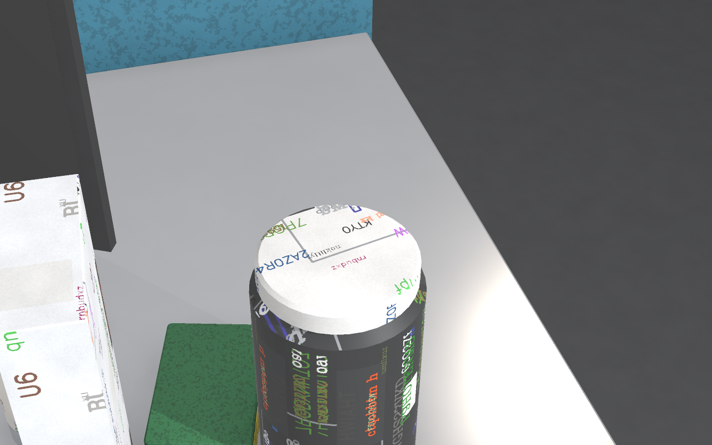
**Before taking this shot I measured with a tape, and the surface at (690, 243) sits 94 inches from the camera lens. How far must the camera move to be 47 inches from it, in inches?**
47 inches

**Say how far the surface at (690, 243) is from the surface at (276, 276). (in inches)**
78.2 inches

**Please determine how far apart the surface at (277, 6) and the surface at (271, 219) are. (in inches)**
11.4 inches

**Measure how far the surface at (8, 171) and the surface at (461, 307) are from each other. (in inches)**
13.2 inches

